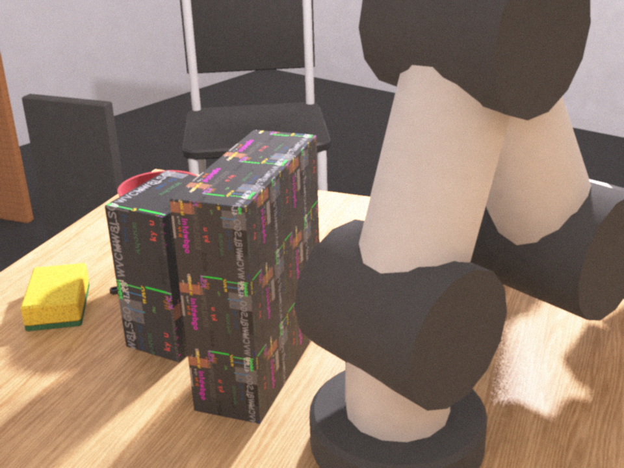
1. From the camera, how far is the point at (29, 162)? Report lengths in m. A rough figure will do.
3.66
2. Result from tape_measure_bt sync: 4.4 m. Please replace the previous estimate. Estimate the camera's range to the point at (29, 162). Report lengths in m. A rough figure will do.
4.4
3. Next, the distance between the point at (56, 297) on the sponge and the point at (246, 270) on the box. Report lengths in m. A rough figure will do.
0.35
